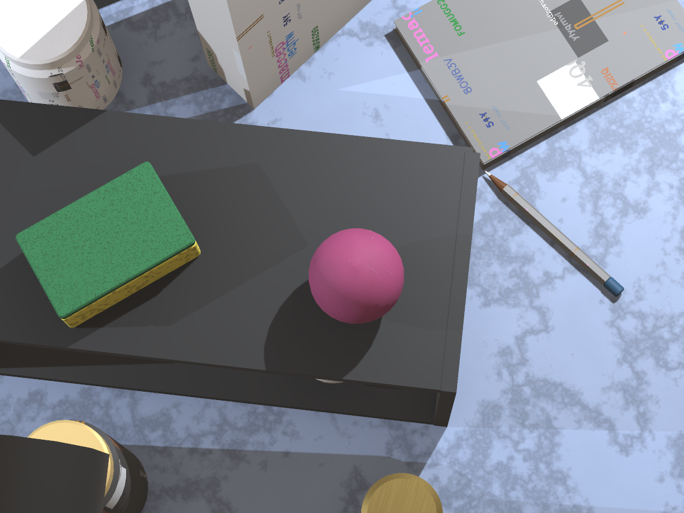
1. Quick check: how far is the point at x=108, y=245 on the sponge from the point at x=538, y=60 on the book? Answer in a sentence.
Between the point at x=108, y=245 on the sponge and the point at x=538, y=60 on the book, the distance is 39.7 cm.
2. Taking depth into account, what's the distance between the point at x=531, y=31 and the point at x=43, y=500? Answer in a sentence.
In the real scene, the point at x=531, y=31 and the point at x=43, y=500 are separated by 80.5 cm, point to point.
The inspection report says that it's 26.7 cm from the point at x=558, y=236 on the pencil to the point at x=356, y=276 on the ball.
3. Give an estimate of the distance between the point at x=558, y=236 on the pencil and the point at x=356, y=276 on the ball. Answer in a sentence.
Going straight from the point at x=558, y=236 on the pencil to the point at x=356, y=276 on the ball covers 26.7 cm.
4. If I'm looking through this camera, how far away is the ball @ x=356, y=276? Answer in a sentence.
The ball @ x=356, y=276 has a depth from the camera of 88.1 cm.
